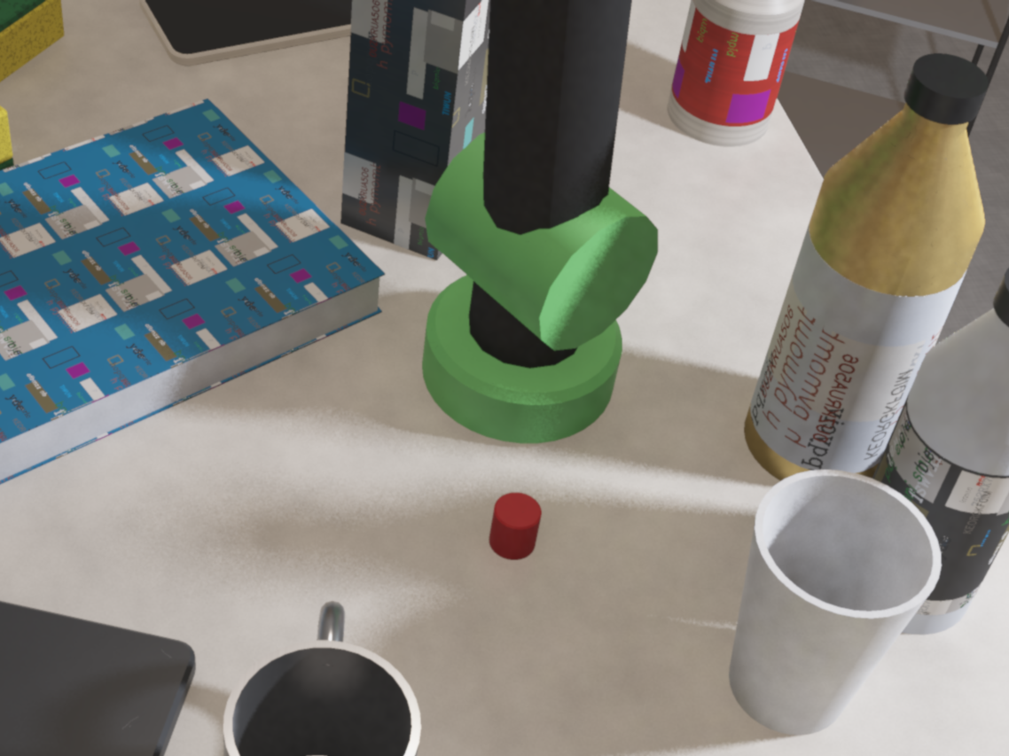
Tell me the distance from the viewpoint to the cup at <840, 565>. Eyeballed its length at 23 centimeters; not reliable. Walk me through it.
Real size ≈ 11.2 cm
Edges: (734, 697), (889, 487)
Apparent size = √((889 - 734)² + (697 - 487)²) = 261 px
Focal length ≈ 1620 px
Depth = focal length · real size / apparent size = 1620 · 11.2 / 261 = 69.5 cm
